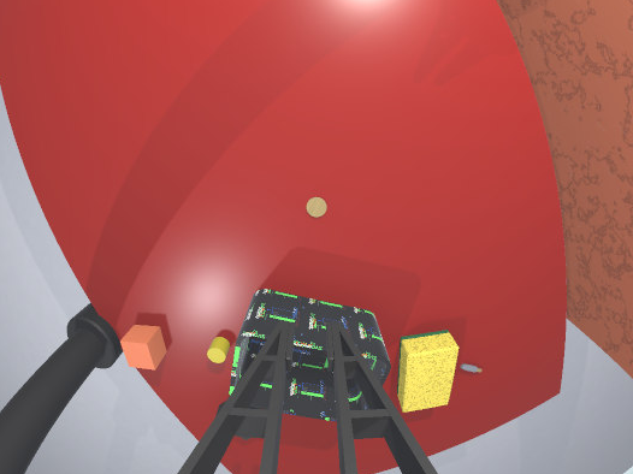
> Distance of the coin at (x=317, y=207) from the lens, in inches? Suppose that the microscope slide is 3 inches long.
12.6
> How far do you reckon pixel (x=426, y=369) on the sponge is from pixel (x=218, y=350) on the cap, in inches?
9.7
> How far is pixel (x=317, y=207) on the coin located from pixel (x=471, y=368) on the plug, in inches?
12
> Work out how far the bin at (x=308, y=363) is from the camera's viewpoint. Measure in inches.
14.7
